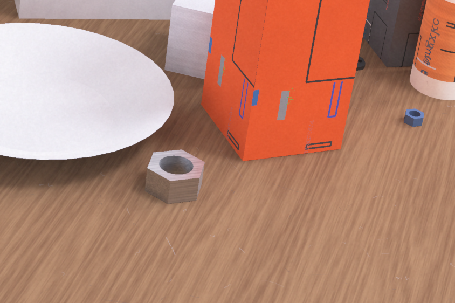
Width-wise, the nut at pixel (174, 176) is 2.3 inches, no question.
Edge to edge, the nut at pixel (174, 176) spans 2.3 inches.
